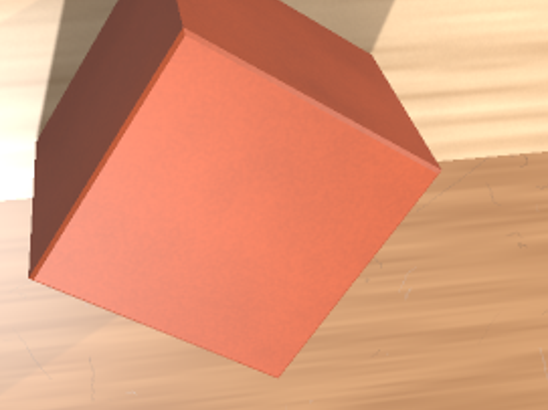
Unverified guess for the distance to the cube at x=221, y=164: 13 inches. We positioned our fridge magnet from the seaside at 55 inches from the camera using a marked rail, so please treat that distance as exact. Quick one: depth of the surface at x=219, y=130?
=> 7 inches
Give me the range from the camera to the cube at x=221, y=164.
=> 7 inches
